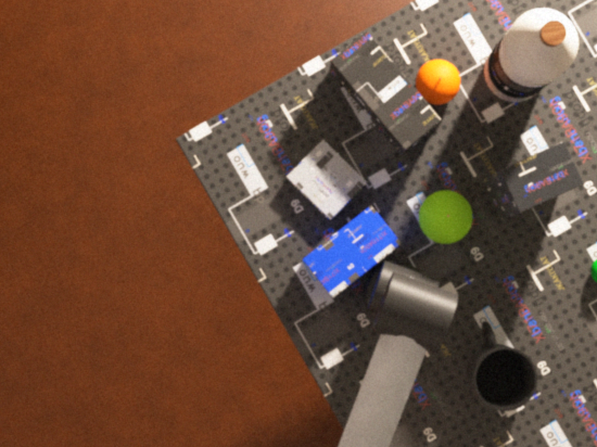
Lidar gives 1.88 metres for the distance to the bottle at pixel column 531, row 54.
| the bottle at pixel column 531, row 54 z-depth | 1.88 metres |
